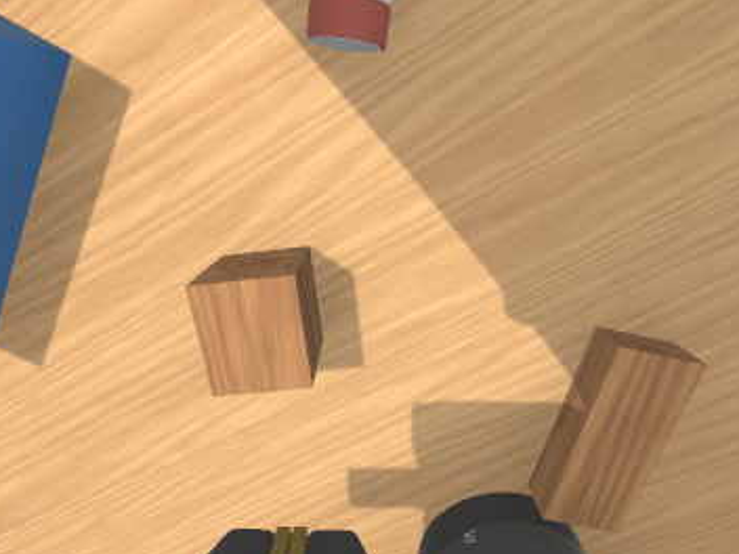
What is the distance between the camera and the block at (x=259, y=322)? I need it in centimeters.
Its depth is about 11.7 centimetres.
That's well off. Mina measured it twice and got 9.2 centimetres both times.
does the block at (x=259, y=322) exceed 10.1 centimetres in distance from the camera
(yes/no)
no
